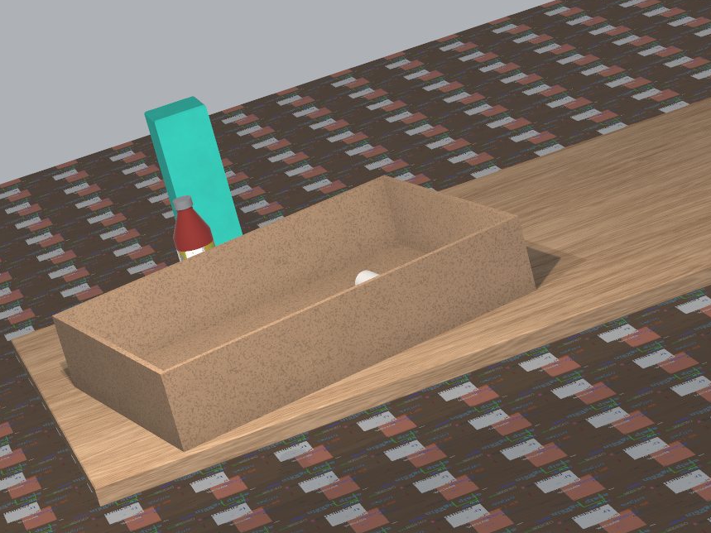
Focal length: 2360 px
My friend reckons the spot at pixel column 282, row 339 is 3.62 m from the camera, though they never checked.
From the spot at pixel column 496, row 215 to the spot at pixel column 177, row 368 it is 0.57 m.
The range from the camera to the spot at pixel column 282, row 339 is 3.3 m.
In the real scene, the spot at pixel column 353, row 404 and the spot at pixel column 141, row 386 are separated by 0.3 m, point to point.
